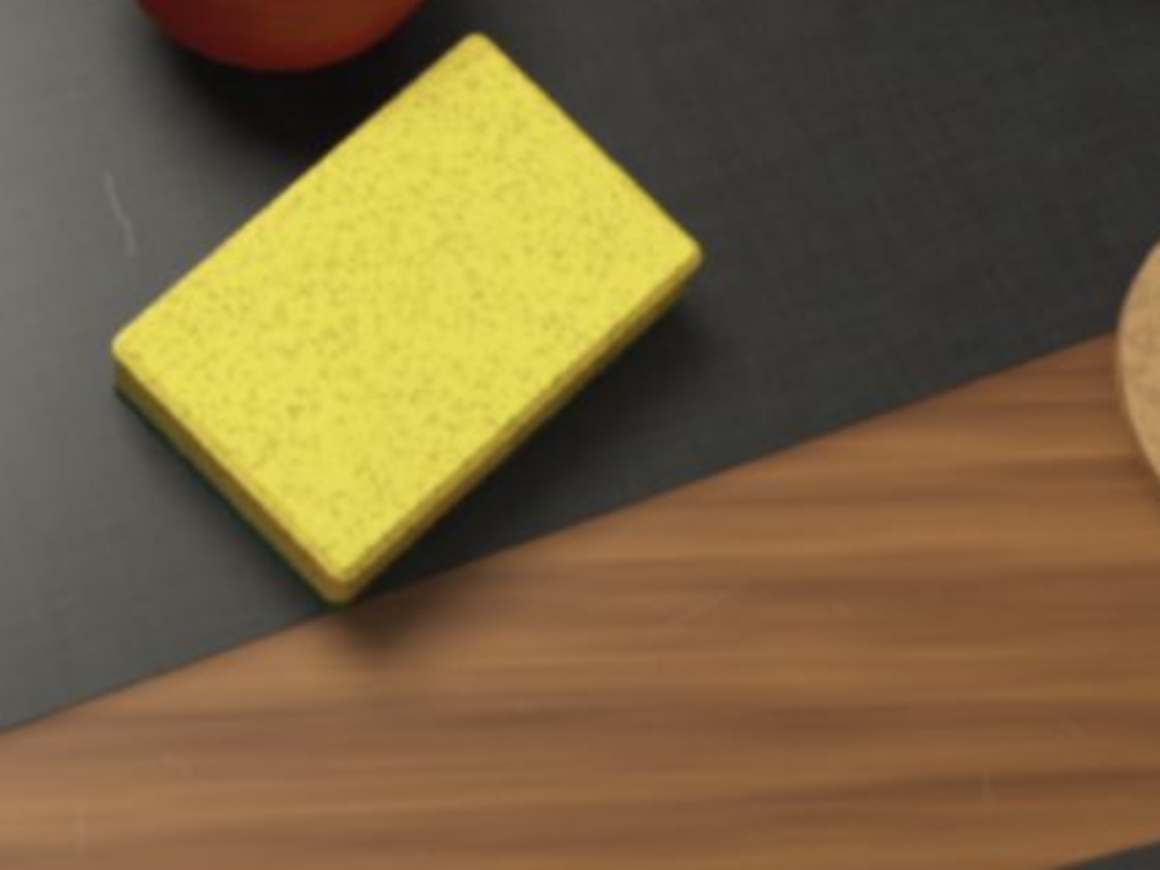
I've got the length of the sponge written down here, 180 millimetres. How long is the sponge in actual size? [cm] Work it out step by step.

True size = 18.0 cm (given)
So the length is 18.0 cm.
